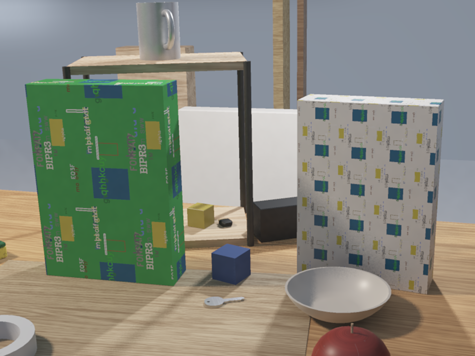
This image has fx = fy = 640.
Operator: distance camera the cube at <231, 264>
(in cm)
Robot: 92.2 centimeters or so.
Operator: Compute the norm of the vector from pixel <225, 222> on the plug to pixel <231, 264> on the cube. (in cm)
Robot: I'd say 20.4 centimeters.
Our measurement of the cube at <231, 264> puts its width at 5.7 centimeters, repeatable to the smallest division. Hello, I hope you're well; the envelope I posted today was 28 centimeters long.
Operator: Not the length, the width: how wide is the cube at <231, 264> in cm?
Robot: 5.7 centimeters
